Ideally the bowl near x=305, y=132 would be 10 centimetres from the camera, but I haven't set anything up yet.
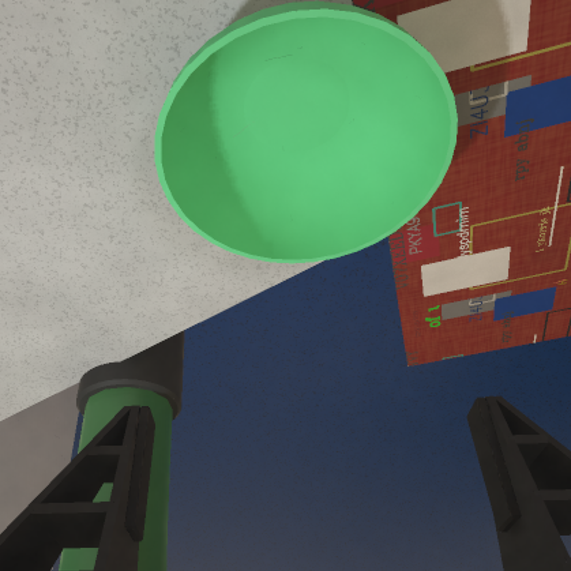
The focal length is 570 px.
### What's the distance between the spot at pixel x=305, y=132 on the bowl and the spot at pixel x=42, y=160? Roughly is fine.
15 centimetres

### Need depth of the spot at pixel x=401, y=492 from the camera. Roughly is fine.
262 centimetres

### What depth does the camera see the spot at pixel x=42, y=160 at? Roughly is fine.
32 centimetres

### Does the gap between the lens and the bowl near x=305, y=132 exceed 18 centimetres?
Yes

